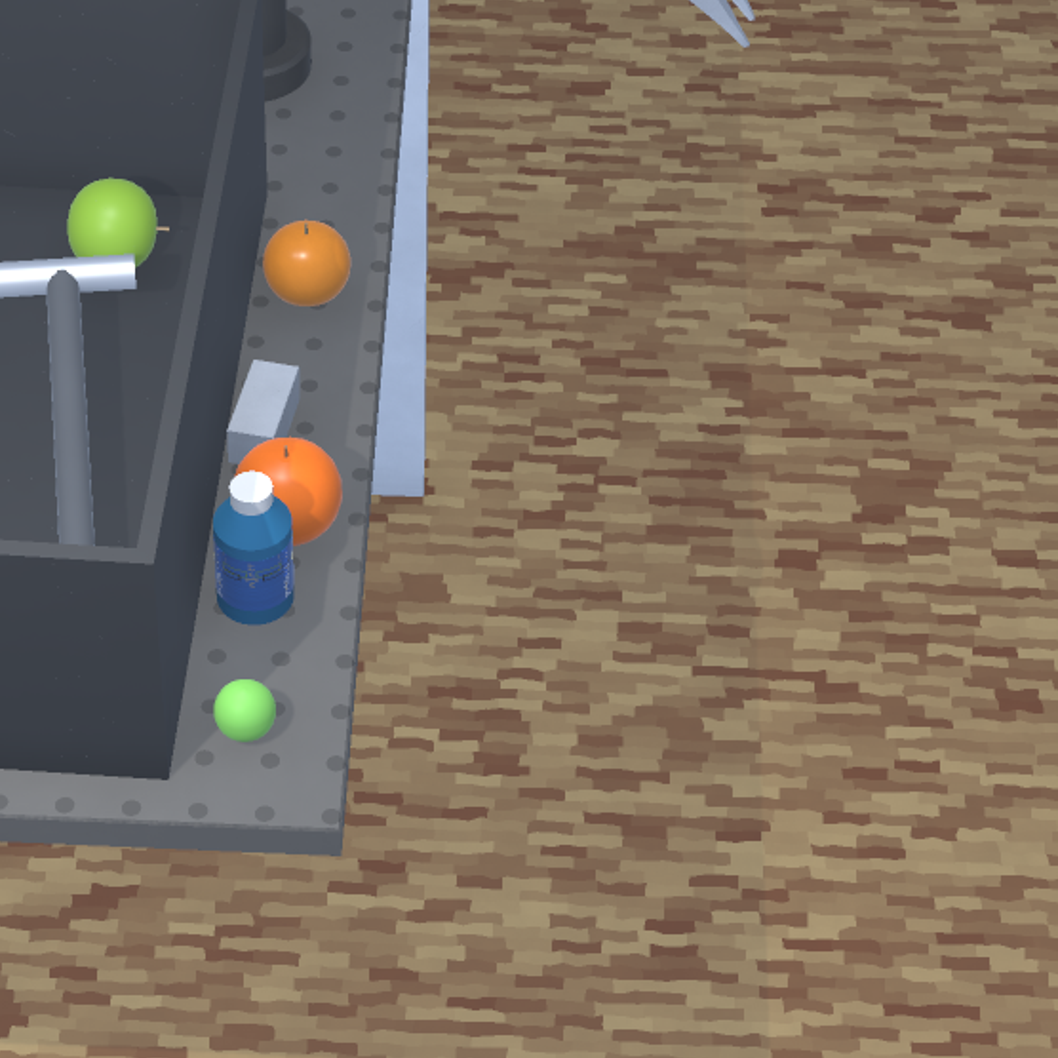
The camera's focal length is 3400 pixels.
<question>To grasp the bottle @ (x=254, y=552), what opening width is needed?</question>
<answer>0.05 m</answer>
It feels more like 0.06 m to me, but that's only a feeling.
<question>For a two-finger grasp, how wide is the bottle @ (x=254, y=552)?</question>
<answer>0.05 m</answer>
